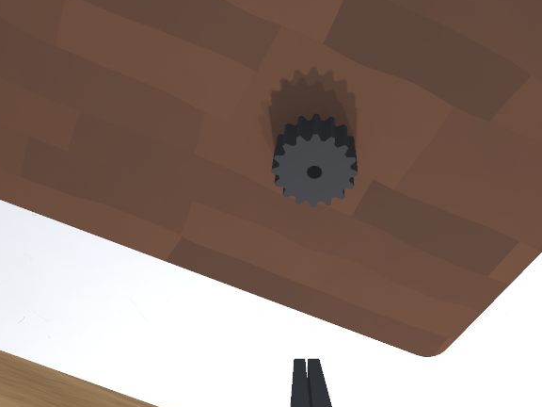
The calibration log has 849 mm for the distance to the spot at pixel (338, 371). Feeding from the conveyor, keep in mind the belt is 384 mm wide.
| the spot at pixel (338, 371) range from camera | 849 mm |
